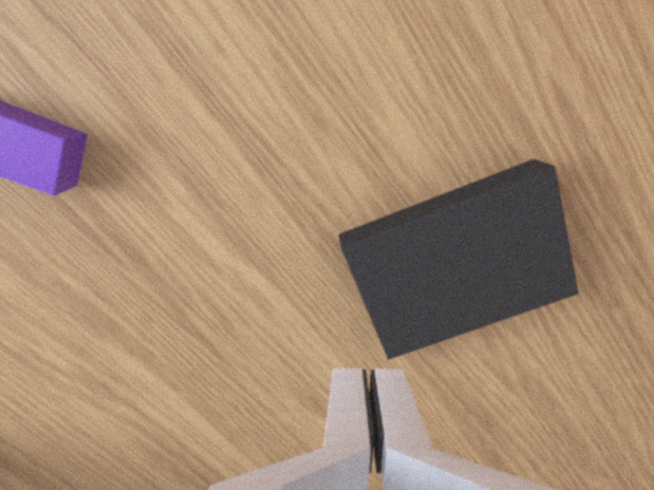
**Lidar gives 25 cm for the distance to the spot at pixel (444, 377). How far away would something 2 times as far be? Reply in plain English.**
That would be 50 cm.

